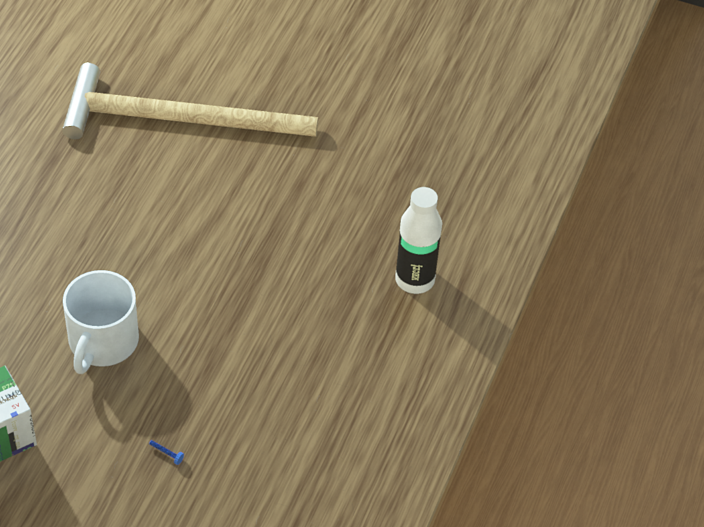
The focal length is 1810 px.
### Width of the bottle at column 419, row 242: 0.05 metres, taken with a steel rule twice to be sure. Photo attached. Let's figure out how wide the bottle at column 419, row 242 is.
0.05 metres

